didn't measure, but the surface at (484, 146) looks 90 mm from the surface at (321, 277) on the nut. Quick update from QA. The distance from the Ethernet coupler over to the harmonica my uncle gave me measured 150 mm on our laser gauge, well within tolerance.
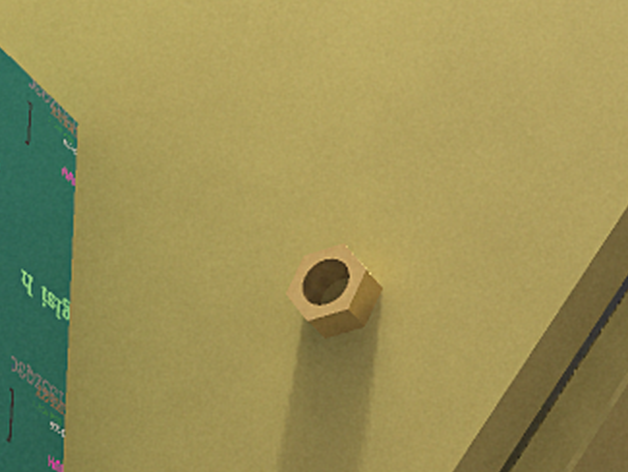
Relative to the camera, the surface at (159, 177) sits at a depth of 402 mm.
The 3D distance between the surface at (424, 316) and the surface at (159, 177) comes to 85 mm.
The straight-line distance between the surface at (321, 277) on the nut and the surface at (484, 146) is 44 mm.
